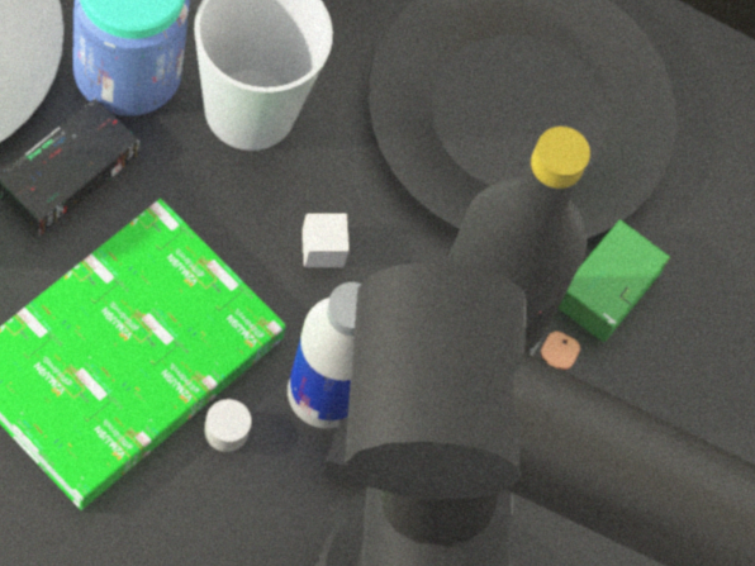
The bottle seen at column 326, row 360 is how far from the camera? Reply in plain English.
Approximately 143 cm.
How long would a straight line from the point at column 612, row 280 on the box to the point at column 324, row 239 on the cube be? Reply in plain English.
20 cm or so.
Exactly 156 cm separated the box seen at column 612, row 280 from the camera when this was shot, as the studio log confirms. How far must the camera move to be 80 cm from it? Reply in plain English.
It works out to 76 cm.
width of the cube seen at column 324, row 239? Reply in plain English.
3 cm wide.
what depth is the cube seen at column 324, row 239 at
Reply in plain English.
Depth: 155 cm.
